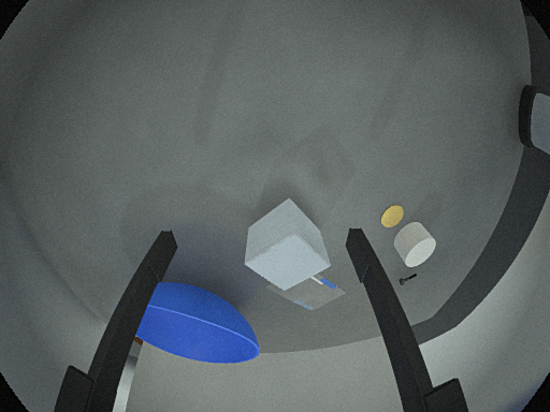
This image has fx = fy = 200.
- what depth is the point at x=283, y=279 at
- 13.5 cm.
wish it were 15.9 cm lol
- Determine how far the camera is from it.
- 13.5 cm.
